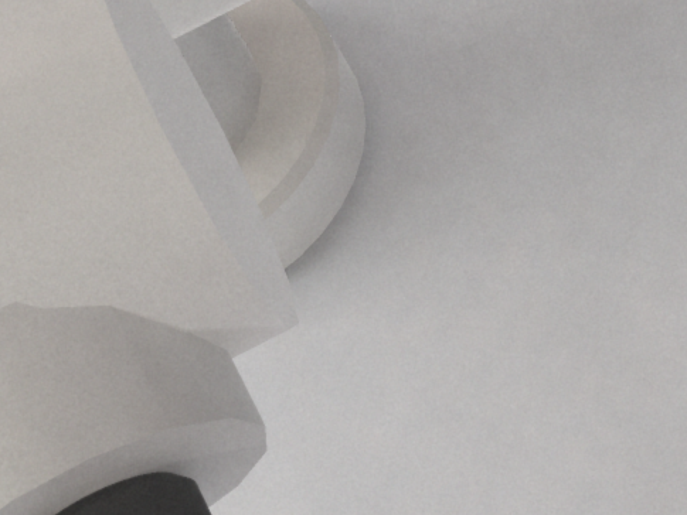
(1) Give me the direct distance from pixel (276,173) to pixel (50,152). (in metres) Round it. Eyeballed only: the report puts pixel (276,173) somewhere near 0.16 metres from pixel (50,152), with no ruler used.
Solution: 0.34 metres
